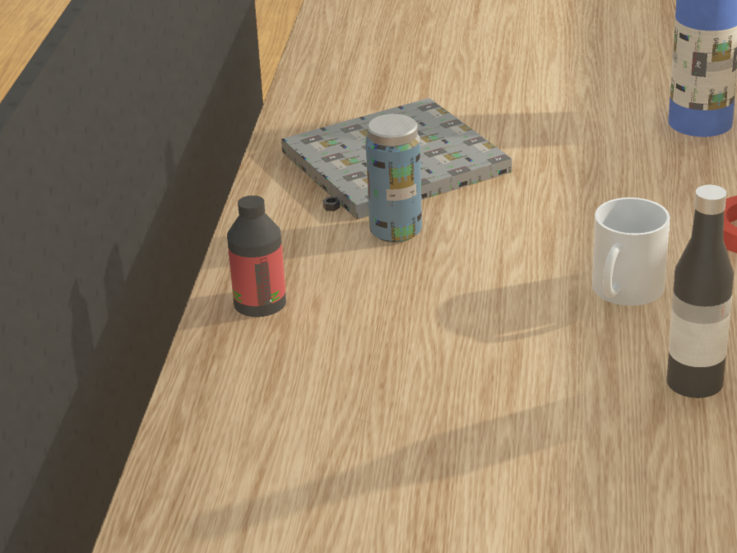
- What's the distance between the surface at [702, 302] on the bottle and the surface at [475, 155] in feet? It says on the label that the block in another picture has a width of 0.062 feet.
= 1.8
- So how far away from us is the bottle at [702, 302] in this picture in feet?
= 5.4
